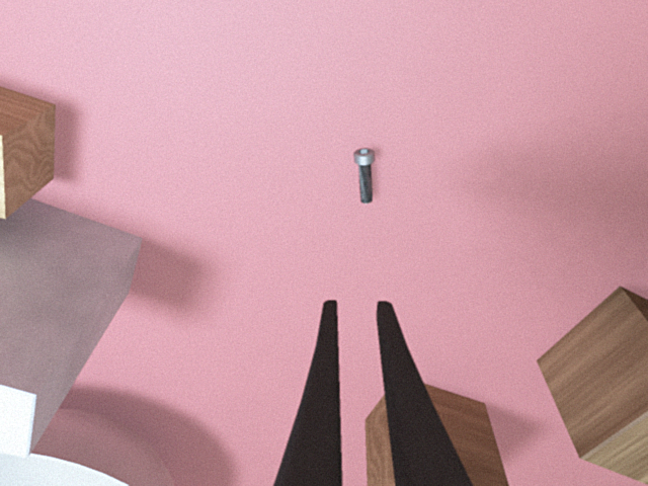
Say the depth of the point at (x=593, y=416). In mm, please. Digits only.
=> 227
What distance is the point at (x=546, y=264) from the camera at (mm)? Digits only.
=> 240
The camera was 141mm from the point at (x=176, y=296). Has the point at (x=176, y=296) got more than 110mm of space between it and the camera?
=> yes
